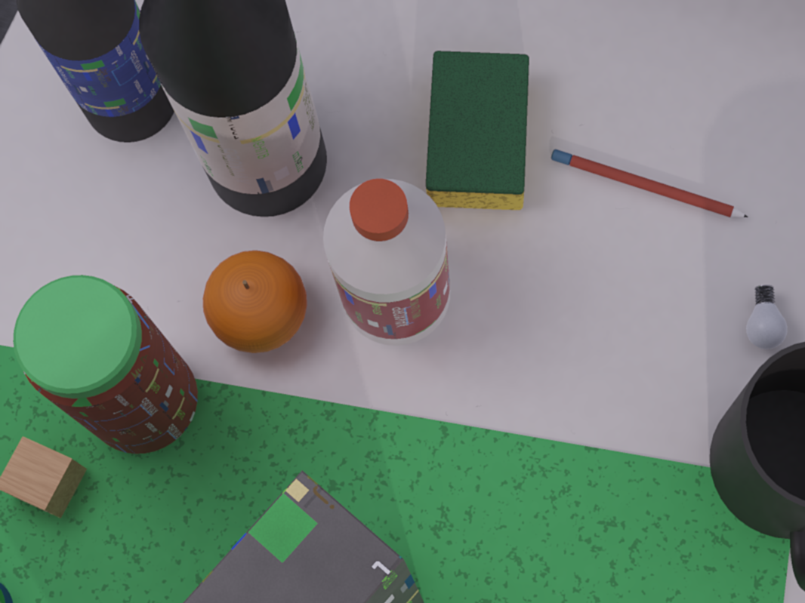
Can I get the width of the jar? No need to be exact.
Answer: 7 cm
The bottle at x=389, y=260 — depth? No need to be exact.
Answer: 75 cm
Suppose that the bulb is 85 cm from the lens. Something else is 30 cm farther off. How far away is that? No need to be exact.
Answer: 115 cm
